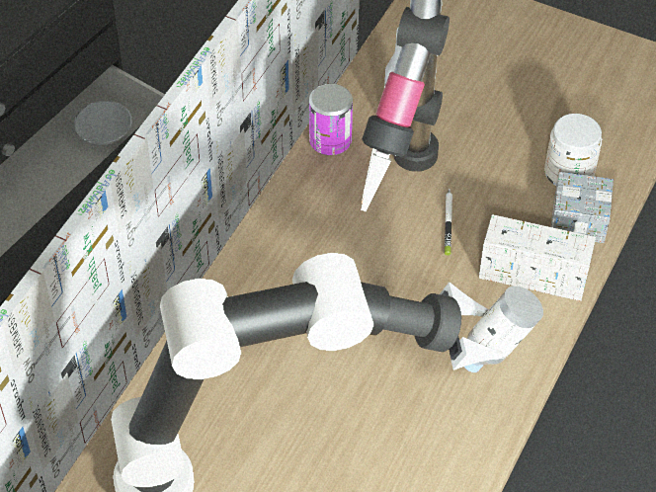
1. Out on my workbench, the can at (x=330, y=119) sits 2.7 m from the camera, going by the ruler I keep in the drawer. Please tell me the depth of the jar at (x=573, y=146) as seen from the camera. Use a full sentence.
The camera depth at the jar at (x=573, y=146) is 2.65 m.
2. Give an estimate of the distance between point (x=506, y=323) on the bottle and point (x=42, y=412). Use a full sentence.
A straight line from point (x=506, y=323) on the bottle to point (x=42, y=412) would be 0.83 m long.
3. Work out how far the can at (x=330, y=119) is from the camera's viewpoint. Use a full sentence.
Relative to the camera, the can at (x=330, y=119) sits at a depth of 2.7 m.
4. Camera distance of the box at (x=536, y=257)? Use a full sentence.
The distance between the lens and the box at (x=536, y=257) is 2.53 m.
